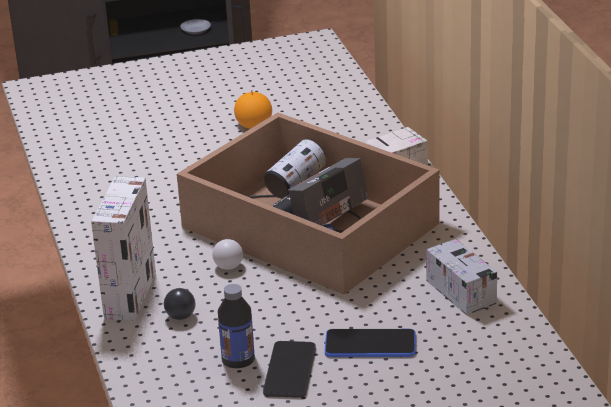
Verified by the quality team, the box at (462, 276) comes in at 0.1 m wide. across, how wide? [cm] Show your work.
True size = 10.0 cm (as stated)
No estimate is needed, so the answer is 10.0 cm.
